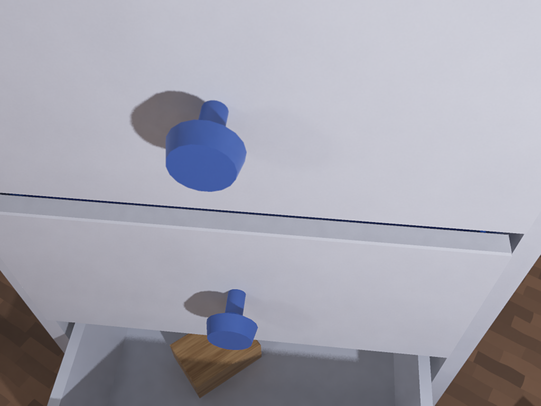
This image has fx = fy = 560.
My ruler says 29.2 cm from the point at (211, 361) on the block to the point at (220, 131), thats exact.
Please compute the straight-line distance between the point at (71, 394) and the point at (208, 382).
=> About 10 cm
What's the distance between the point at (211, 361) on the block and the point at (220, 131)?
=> 29.2 cm
